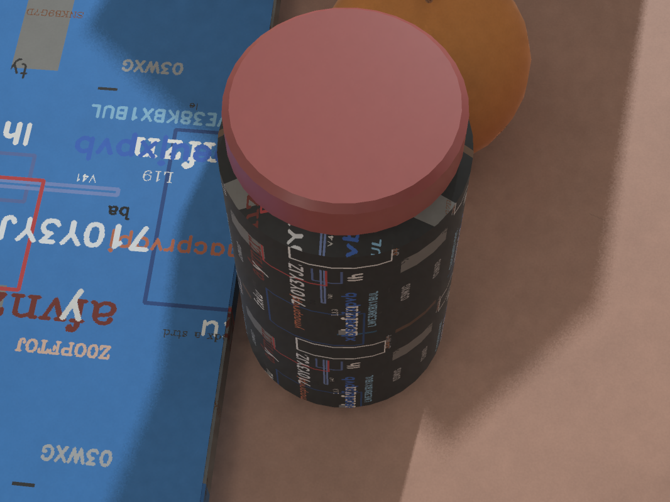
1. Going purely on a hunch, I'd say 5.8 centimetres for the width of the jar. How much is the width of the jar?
6.6 centimetres wide.
